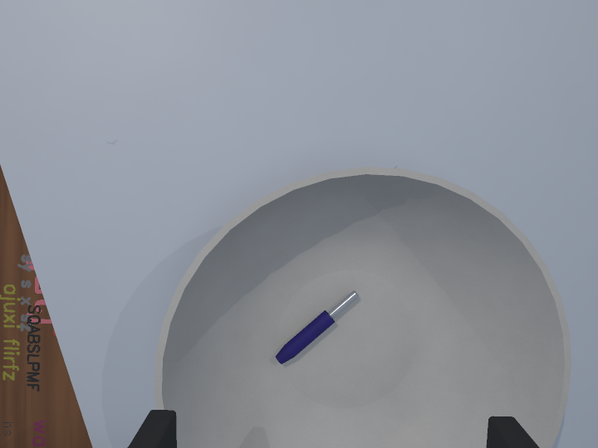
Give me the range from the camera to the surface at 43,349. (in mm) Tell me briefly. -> About 237 millimetres from the camera.
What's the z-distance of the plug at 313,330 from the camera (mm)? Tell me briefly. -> Looks like 234 millimetres.
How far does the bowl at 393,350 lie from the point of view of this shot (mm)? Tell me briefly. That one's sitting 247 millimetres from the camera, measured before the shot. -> 247 millimetres from the camera.
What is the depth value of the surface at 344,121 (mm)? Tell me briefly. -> Depth: 238 millimetres.
